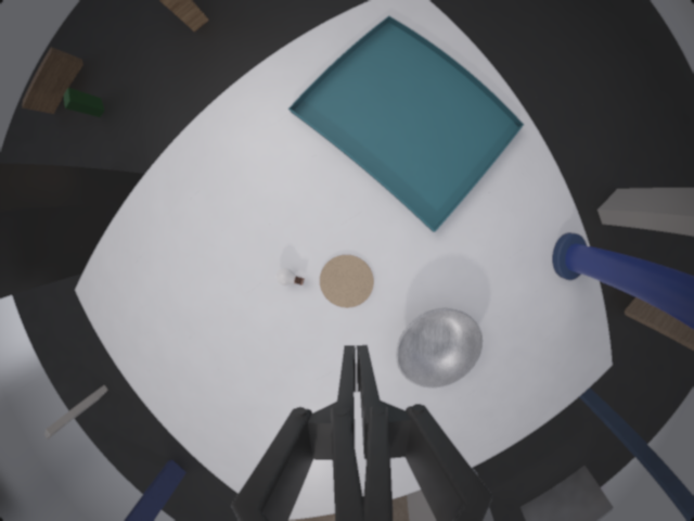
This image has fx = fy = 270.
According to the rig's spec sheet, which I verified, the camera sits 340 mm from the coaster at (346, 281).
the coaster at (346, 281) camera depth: 340 mm
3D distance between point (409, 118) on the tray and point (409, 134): 21 mm
